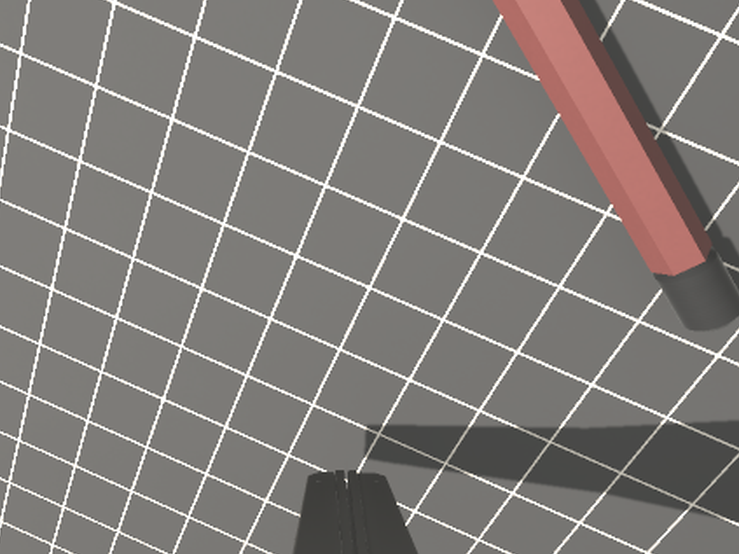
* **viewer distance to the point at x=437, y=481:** 13 cm
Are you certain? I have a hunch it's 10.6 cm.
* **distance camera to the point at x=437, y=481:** 13 cm
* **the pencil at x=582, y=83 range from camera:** 9 cm
